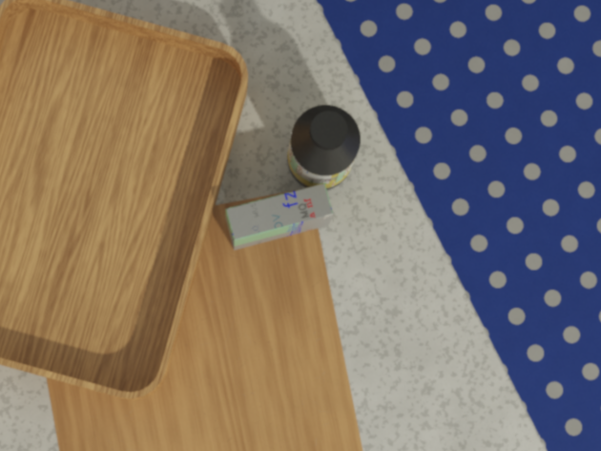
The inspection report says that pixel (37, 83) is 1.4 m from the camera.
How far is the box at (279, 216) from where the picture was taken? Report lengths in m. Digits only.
1.33
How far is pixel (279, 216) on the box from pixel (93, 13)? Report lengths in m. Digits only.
0.24
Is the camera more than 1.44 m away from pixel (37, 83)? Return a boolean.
false
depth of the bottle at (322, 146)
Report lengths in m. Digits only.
1.27
